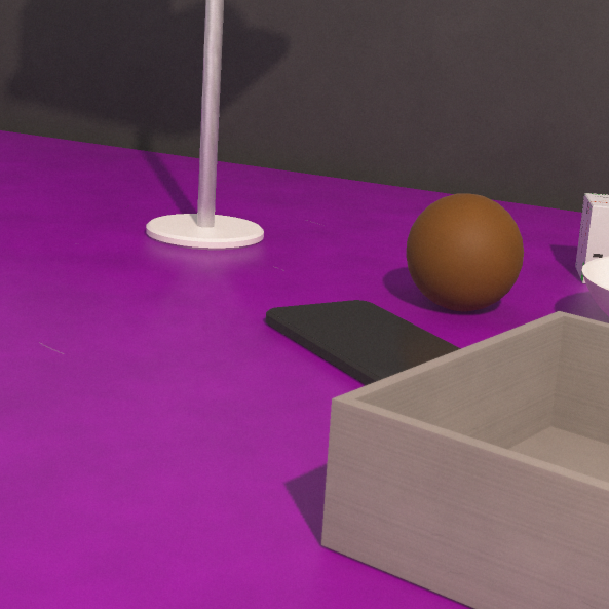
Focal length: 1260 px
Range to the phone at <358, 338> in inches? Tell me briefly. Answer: The distance from the camera to the phone at <358, 338> is 26.8 in.
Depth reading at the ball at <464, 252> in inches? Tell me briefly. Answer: The distance from the camera to the ball at <464, 252> is 29.1 in.
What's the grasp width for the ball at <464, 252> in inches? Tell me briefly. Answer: The ball at <464, 252> measures 2.8 in across.
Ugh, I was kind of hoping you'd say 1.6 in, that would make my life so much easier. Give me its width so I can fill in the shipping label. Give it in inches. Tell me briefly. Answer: In reality, the ball at <464, 252> is 2.8 in wide.
